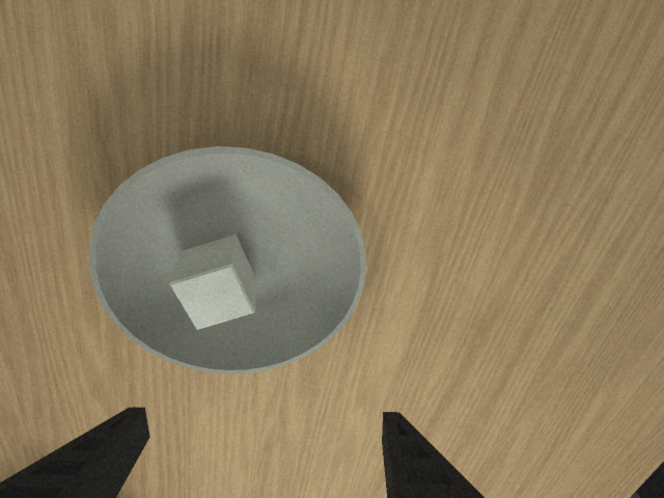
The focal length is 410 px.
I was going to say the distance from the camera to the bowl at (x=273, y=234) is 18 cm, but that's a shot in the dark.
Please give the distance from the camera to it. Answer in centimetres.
22 cm
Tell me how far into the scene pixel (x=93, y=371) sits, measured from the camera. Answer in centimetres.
26 cm
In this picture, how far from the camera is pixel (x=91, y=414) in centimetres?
28 cm
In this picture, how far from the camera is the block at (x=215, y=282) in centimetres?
20 cm
